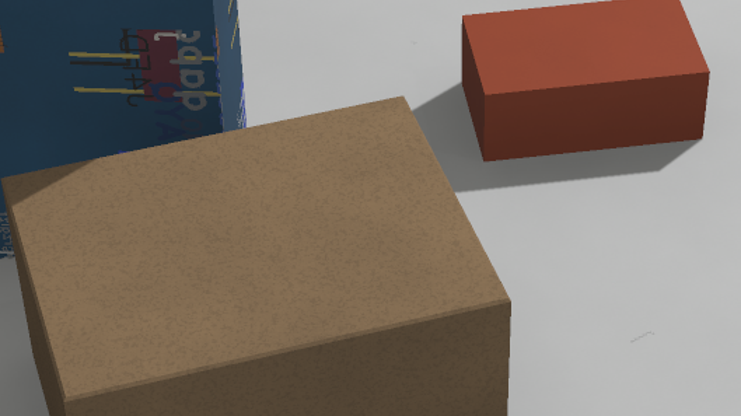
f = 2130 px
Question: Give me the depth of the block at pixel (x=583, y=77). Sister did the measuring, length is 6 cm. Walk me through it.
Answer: True span = 6.0 cm (as stated)
Edges: (463, 89), (706, 65)
Span in the image = √((706 - 463)² + (89 - 65)²) = 244 px
Depth = focal length × true span / span in the image = 2130 × 6.0 / 244 = 52.4 cm
